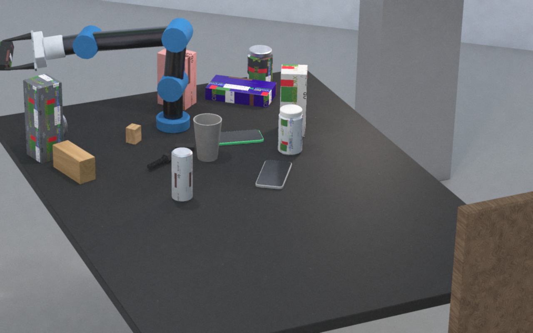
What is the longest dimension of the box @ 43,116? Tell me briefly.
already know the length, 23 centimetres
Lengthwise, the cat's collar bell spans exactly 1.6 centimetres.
23 centimetres end to end.
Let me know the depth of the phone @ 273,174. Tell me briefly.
The camera is 427 centimetres from the phone @ 273,174.
